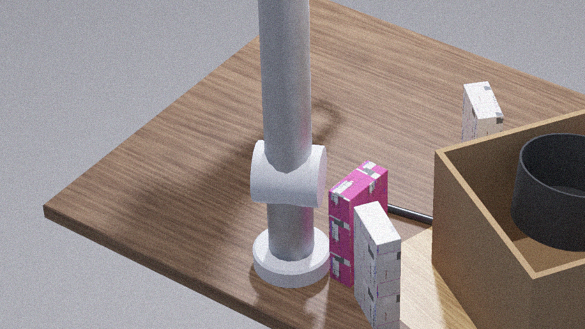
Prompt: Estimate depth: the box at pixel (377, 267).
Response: 7.8 ft

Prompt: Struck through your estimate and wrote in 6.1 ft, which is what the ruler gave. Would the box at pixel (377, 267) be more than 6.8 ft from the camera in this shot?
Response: no

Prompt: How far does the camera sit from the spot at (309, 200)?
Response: 6.3 ft

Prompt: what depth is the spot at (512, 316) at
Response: 6 ft

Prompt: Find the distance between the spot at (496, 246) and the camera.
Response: 5.9 ft

